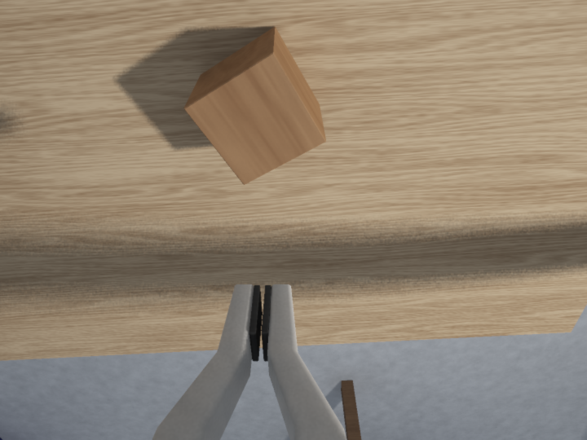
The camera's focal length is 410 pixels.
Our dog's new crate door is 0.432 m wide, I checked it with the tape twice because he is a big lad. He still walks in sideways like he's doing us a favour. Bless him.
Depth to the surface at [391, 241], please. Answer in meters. 0.332
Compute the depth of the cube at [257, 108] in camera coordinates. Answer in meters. 0.206
